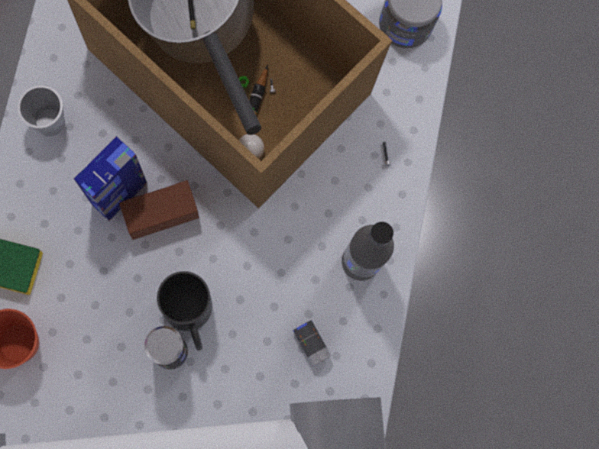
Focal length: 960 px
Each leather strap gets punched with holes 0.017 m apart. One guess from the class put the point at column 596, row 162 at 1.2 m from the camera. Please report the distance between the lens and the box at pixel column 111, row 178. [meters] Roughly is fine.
1.3 m.
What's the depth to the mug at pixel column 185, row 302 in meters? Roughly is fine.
1.4 m.
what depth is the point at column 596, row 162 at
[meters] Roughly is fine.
2.3 m.
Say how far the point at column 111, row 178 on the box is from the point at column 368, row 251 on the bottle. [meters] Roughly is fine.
0.4 m.
